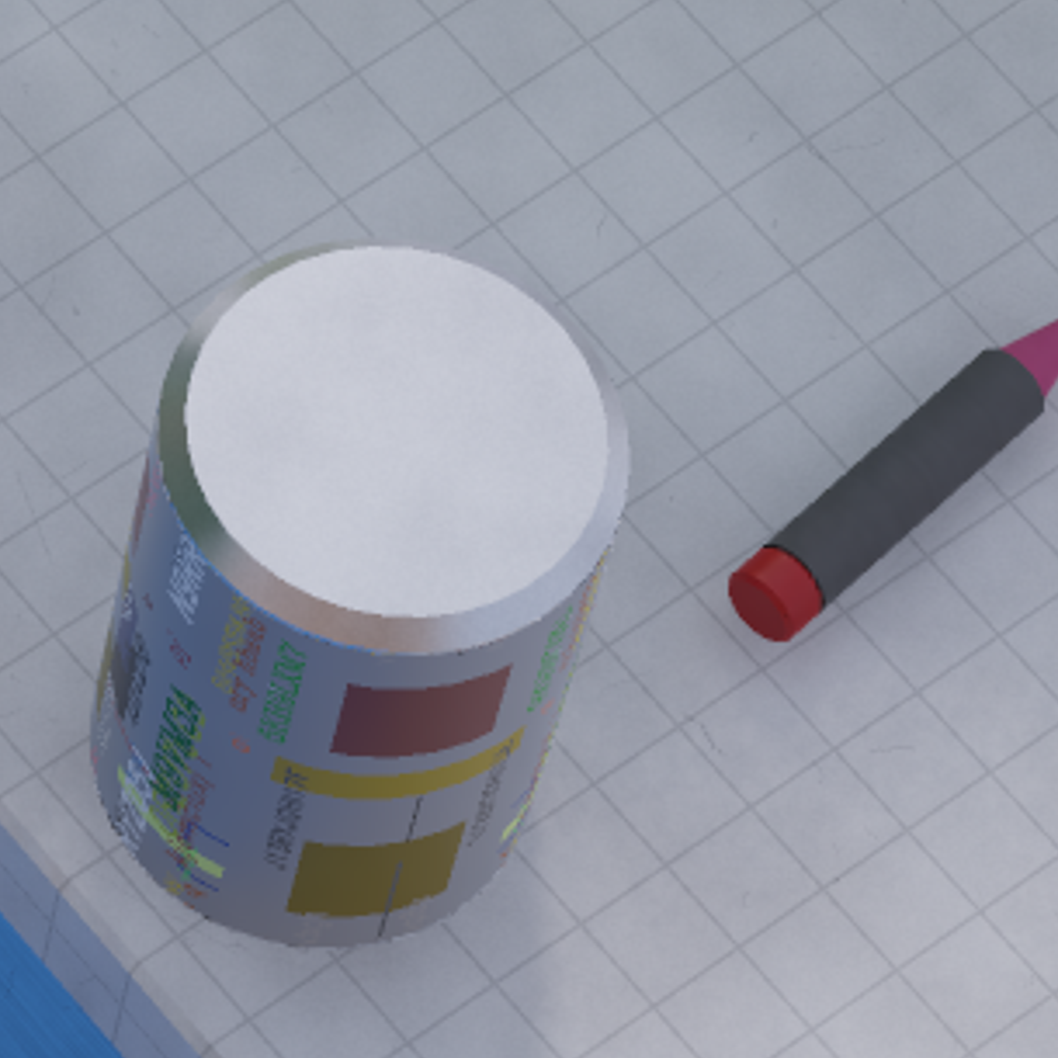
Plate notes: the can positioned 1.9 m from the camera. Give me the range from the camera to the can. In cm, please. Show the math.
Depth ~ 190.0 cm (from the question)
Answer: 190.0 cm
